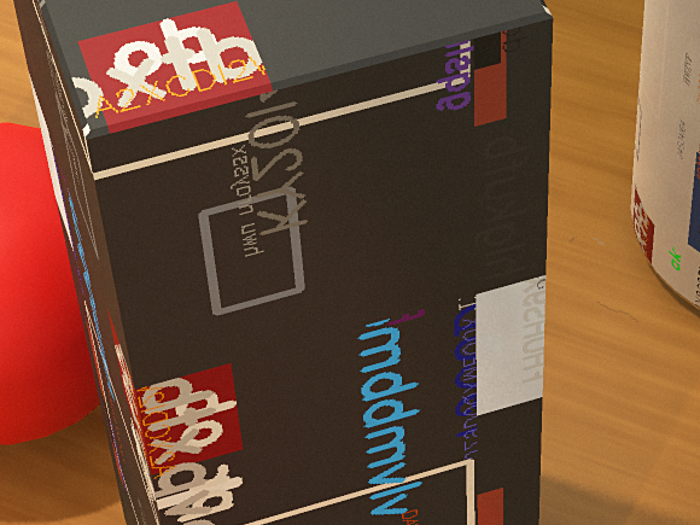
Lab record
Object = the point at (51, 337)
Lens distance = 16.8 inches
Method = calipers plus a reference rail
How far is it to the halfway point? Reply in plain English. That would be 8.4 inches.
